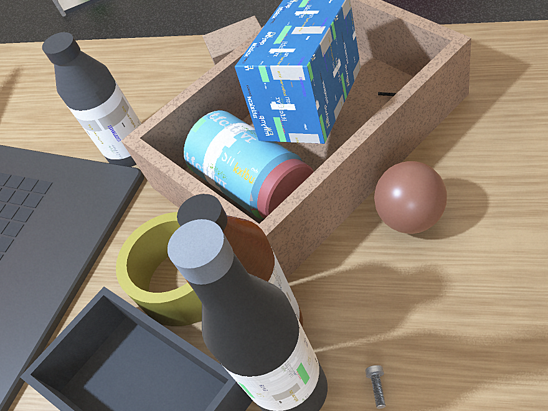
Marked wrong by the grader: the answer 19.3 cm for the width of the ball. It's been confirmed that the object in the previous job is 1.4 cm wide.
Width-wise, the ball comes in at 6.4 cm.
